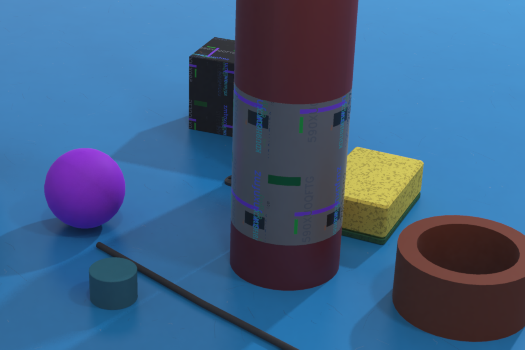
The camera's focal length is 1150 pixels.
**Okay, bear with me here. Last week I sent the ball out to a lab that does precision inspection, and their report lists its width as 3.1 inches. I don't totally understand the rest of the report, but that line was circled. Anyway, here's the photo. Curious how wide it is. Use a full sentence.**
The width across the ball works out to 3.1 inches.

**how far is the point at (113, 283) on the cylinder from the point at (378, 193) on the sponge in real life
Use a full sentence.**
The point at (378, 193) on the sponge and the point at (113, 283) on the cylinder are 11.6 inches apart.

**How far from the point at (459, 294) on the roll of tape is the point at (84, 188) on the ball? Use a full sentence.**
Between the point at (84, 188) on the ball and the point at (459, 294) on the roll of tape, the distance is 14.7 inches.

